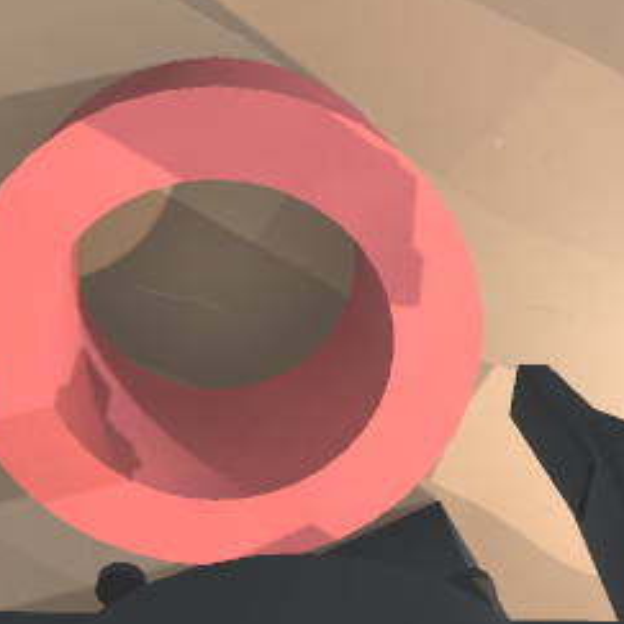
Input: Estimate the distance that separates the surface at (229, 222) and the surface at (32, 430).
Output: About 7.3 cm
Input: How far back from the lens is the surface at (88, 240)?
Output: About 20 cm
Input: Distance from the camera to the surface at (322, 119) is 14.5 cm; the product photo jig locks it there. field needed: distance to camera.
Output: 14.5 cm
